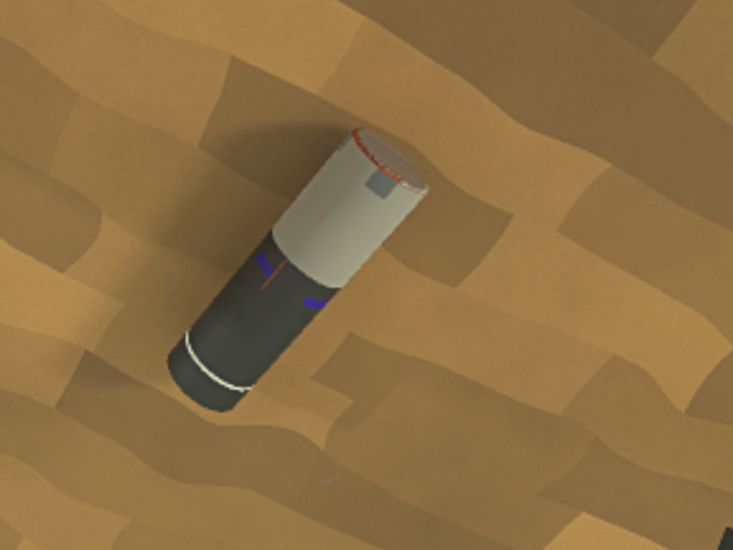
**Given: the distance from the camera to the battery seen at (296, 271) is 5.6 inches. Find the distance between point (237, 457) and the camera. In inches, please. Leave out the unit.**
7

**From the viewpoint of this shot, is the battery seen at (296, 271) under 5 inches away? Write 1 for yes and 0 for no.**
0

